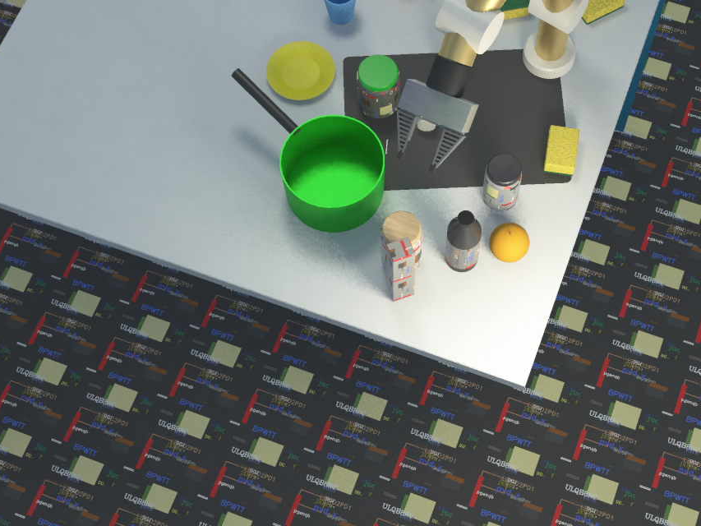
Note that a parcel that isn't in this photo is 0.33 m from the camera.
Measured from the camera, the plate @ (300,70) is 2.67 m away.
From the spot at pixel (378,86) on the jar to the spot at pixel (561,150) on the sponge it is 0.38 m.
